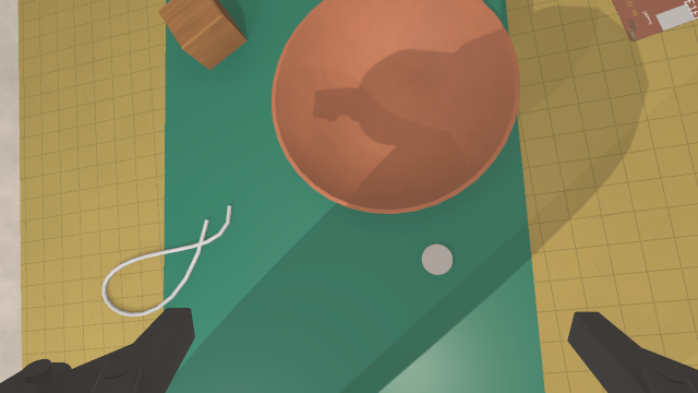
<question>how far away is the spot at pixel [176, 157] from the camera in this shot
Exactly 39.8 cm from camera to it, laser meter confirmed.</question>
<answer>39.8 cm</answer>
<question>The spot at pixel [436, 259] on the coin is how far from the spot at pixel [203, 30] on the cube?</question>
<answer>28.9 cm</answer>
